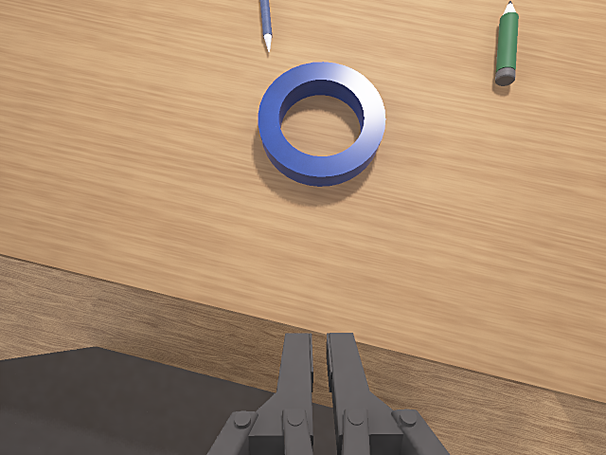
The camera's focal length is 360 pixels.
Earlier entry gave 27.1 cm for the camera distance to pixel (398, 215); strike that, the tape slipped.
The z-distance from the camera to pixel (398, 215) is 32.1 cm.
